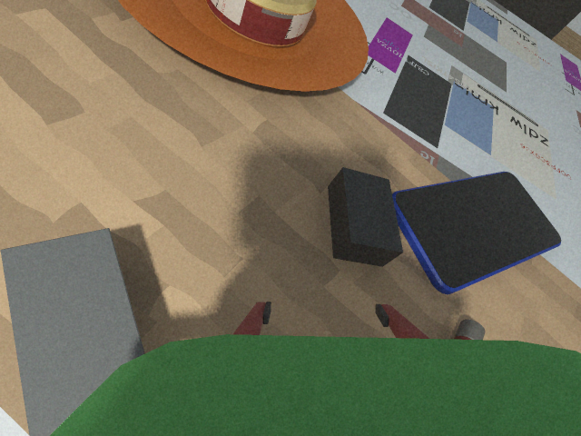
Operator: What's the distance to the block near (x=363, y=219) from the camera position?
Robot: Roughly 20 cm
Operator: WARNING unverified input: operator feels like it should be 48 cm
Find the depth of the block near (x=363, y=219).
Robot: Roughly 20 cm
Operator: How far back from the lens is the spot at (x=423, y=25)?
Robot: Roughly 43.6 cm
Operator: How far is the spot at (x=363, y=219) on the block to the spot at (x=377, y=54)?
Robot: Roughly 22.9 cm
